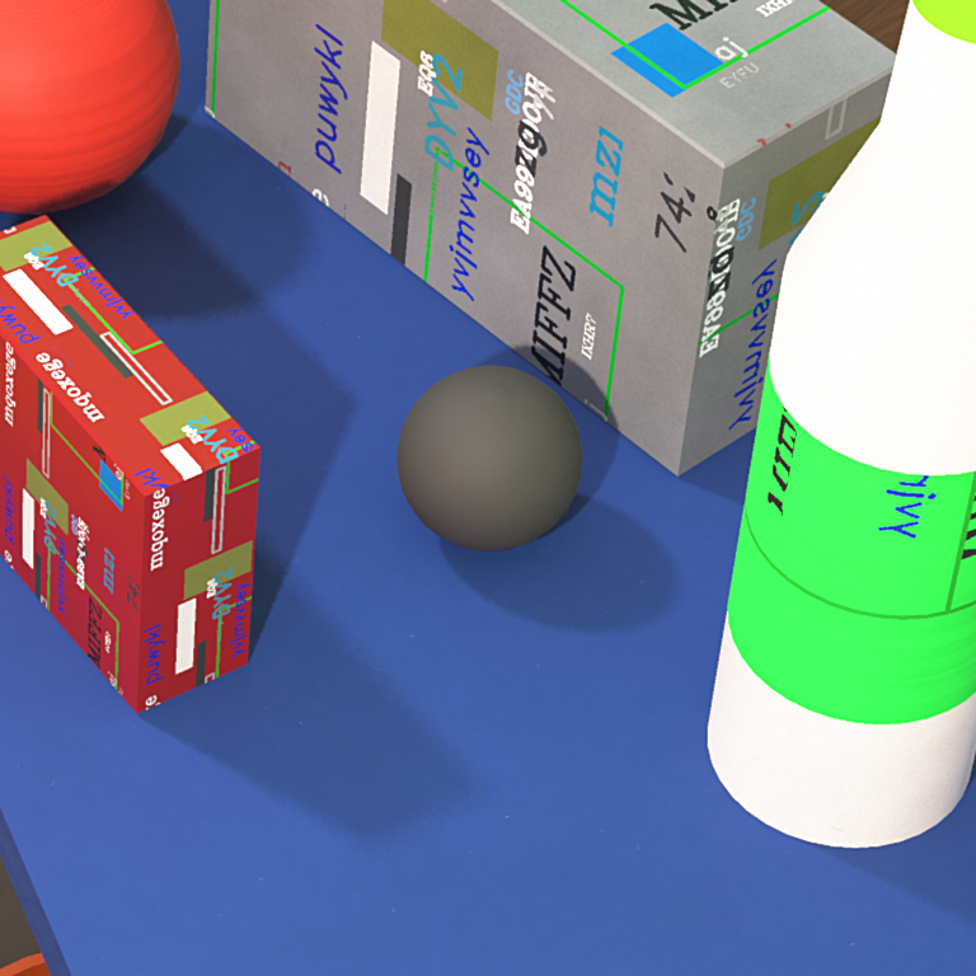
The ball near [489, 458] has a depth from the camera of 102 cm.
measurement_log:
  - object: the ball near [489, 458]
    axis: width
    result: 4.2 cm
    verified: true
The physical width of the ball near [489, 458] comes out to 4.2 cm.
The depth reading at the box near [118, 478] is 96.1 cm.
